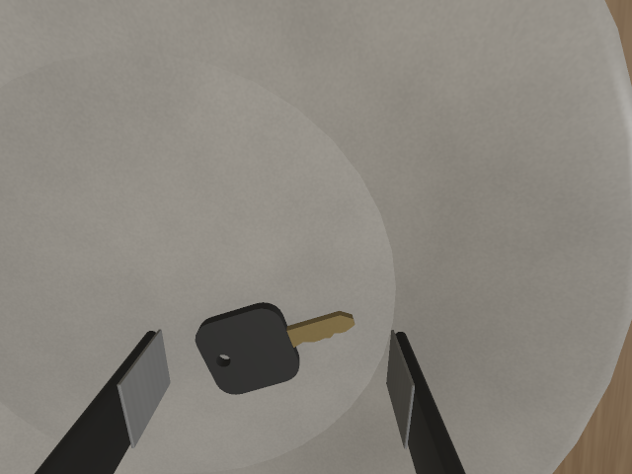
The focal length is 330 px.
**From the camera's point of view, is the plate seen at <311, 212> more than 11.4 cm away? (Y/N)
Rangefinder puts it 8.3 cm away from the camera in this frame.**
N

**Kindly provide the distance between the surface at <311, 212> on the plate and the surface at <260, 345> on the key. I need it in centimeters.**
3.9

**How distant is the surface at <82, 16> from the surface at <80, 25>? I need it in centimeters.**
0.2

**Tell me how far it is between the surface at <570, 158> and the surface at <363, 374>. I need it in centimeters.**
7.4

